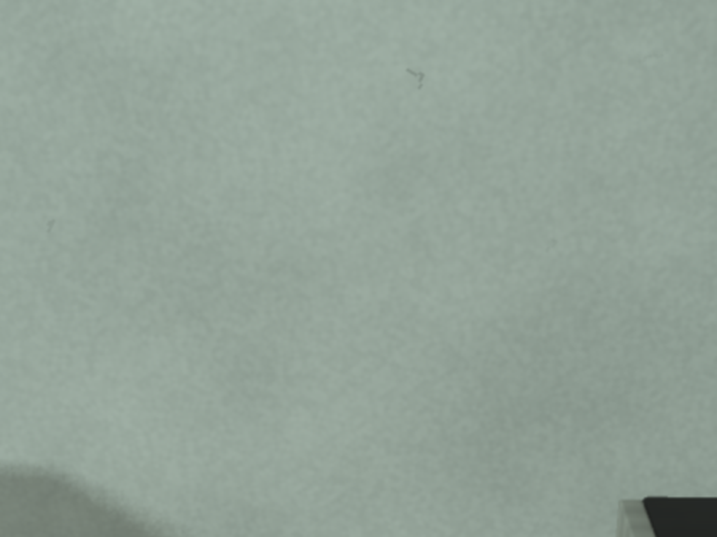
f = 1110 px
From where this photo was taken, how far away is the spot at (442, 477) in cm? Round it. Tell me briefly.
Approximately 11 cm.

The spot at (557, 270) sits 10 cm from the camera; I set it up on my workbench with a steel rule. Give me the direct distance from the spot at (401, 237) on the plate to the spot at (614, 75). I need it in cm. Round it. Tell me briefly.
Straight line: 2 cm.

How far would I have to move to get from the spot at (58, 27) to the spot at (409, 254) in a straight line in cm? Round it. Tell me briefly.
It comes to 4 cm.

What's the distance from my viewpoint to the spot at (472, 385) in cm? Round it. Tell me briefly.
It's 10 cm away.

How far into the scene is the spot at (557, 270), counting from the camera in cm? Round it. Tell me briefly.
10 cm.

